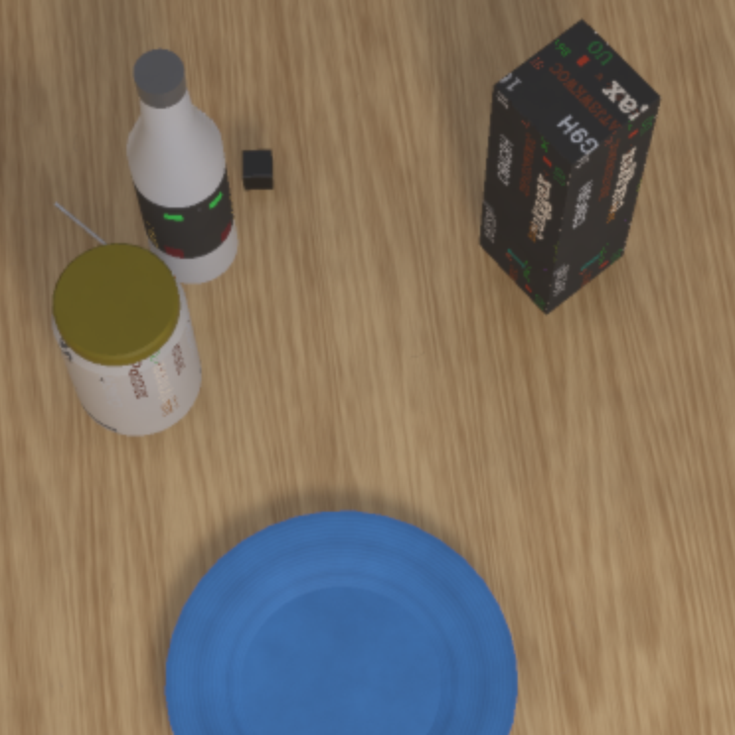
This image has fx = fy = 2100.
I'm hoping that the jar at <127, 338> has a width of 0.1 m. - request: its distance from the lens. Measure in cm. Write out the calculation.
Actual size ≈ 8.0 cm
Opposite edges: (63, 355), (190, 323)
Size in pixels = √((190 − 63)² + (355 − 323)²) = 131 px
Distance = focal length × actual size ÷ size in pixels = 2100 × 8.0 ÷ 131 = 128.2 cm
